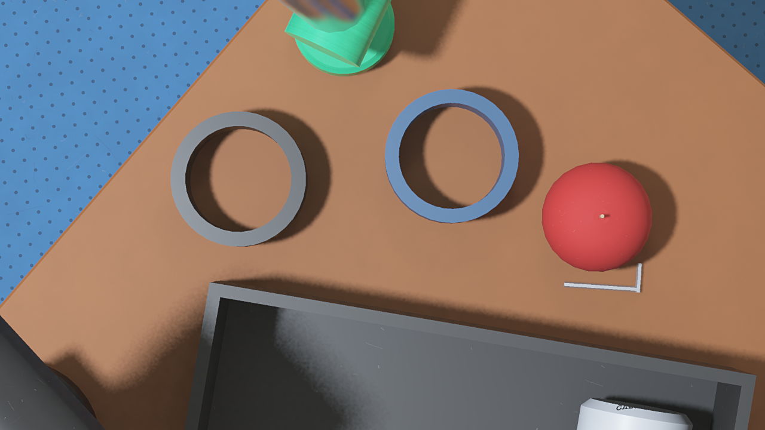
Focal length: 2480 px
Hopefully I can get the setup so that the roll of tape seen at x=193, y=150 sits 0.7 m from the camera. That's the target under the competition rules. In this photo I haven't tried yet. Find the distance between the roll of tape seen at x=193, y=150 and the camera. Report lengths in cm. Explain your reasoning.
True size ≈ 9.7 cm
Edge pixels: (171, 179), (307, 179)
Size in pixels = 307 − 171 = 136 px
Distance from the camera = focal length × true size ÷ size in pixels = 2480 × 9.7 ÷ 136 = 176.9 cm
